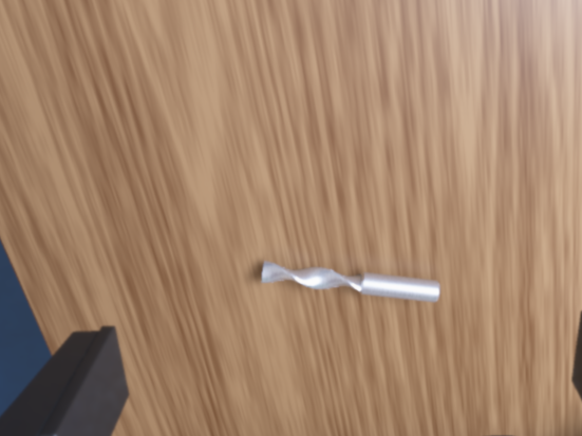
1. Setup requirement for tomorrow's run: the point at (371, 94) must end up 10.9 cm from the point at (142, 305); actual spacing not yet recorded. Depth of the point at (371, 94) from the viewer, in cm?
~29.2 cm
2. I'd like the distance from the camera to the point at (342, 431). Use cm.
~38.7 cm
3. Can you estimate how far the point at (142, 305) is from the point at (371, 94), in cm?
~16.2 cm
